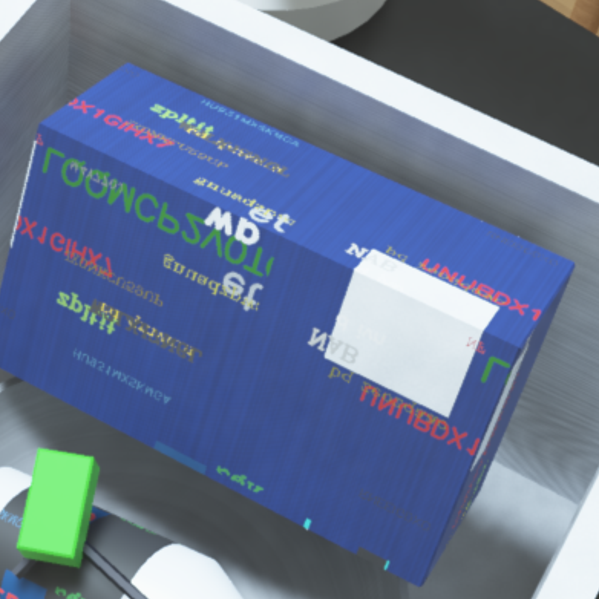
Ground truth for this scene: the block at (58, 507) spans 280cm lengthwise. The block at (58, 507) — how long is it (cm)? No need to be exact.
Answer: About 3cm, going by the photo. Is 280cm a typo?
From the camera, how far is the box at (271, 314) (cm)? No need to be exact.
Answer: 58cm
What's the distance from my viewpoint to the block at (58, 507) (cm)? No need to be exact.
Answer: 57cm
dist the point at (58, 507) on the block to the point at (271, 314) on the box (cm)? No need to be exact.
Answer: 9cm
